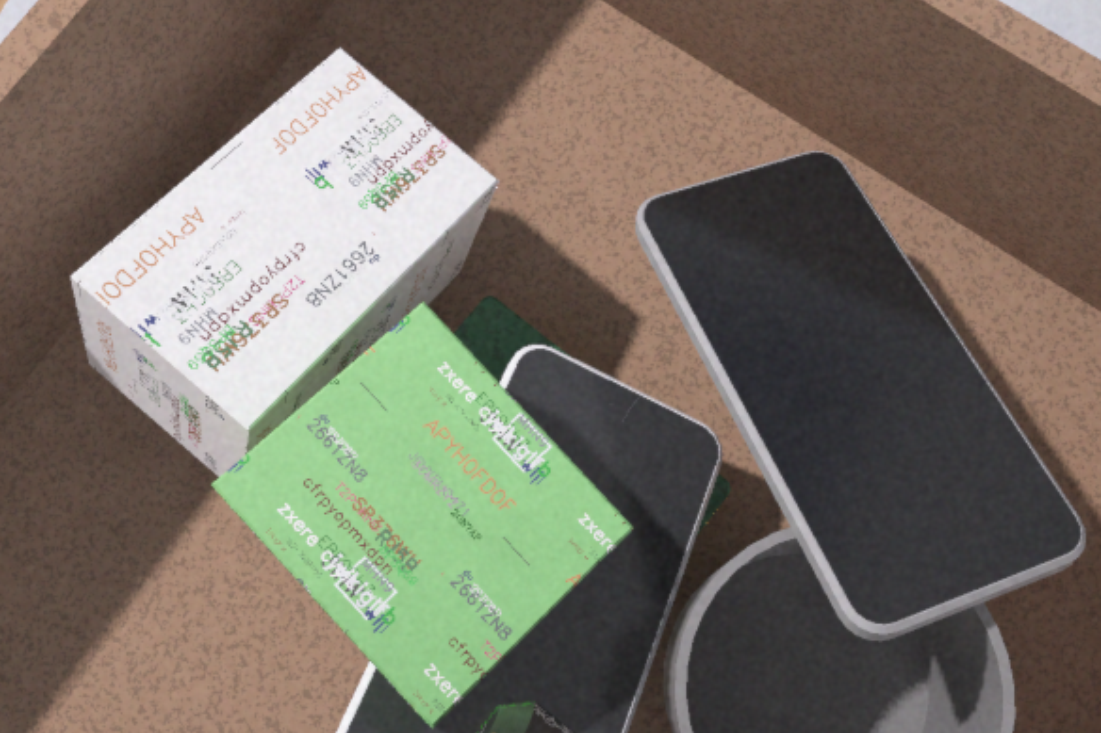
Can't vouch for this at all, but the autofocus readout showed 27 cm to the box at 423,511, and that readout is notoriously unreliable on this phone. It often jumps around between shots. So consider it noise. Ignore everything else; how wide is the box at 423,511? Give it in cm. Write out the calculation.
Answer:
Distance ≈ 34.1 cm
Opposite edges: (315, 394), (533, 628)
Size in pixels = √((533 − 315)² + (628 − 394)²) = 320 px
Focal length ≈ 1310 px
Real size = distance × size in pixels / focal length = 34.1 × 320 / 1310 = 8.3 cm
